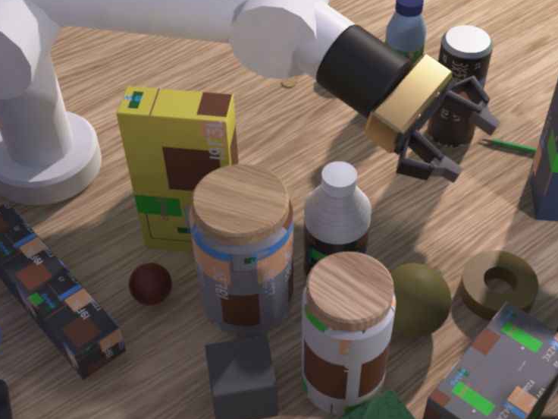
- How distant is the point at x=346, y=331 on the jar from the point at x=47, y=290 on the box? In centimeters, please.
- 29.3 centimetres.
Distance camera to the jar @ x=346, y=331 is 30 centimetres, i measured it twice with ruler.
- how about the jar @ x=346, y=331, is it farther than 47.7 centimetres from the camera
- No.
